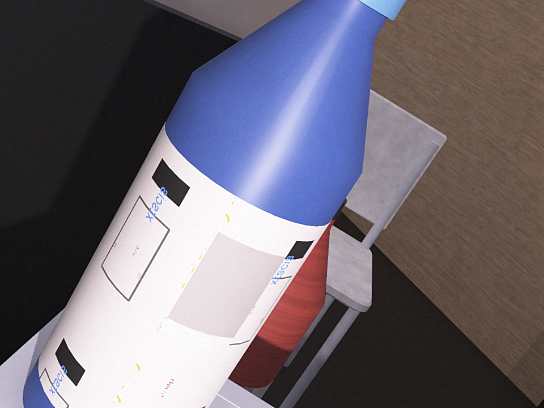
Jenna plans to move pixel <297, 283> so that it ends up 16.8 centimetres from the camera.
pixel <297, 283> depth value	52.4 centimetres.
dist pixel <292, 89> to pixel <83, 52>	40 centimetres.
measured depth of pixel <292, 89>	21.8 centimetres.
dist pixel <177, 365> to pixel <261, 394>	34.2 centimetres.
